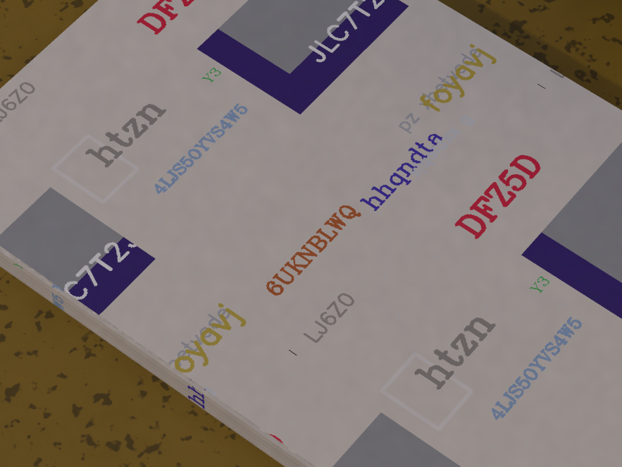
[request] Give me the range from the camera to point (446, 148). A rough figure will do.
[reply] around 69cm
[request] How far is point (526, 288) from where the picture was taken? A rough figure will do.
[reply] around 66cm
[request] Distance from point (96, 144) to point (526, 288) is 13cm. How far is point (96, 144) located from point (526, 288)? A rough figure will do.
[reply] 13cm
